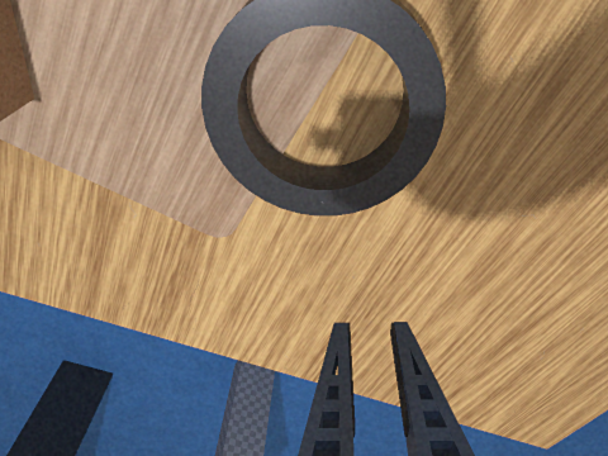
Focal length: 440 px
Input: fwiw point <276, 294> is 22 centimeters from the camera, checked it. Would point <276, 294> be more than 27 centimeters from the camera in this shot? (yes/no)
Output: no
